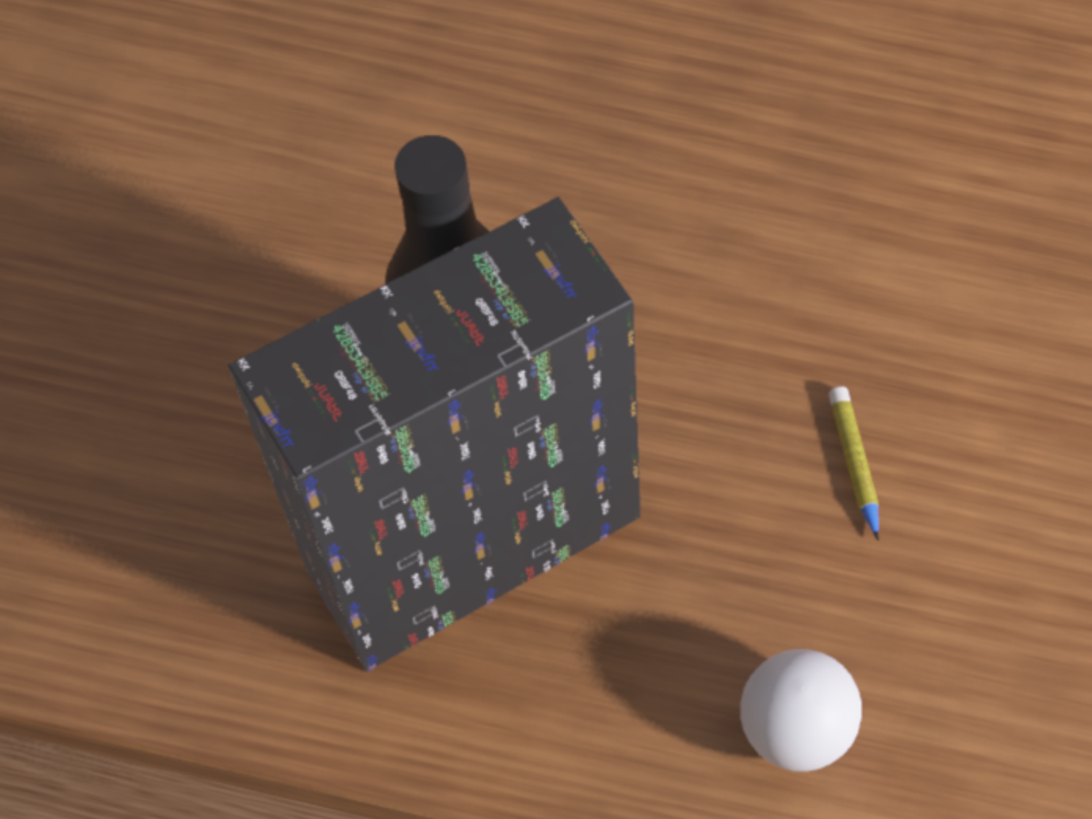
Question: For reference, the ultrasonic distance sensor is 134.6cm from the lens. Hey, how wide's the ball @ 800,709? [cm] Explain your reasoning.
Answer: Distance ≈ 98.8 cm
Edge pixels: (758, 668), (843, 752)
Span in the image = √((843 − 758)² + (752 − 668)²) = 120 px
Focal length ≈ 2140 px
Actual span = distance × span in the image ÷ focal length = 98.8 × 120 ÷ 2140 = 5.5 cm
